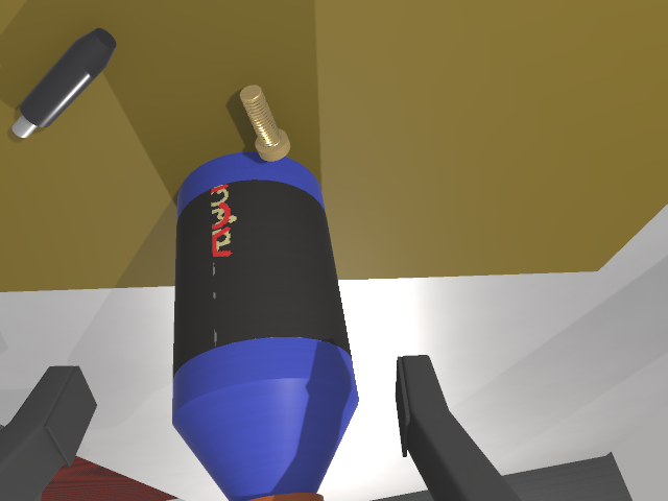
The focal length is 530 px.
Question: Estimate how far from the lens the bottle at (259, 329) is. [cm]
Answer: 16.3 cm.

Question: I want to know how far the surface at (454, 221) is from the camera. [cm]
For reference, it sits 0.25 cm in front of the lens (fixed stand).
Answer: It looks closer to 26.7 cm, so I'd double-check that 0.25 cm.

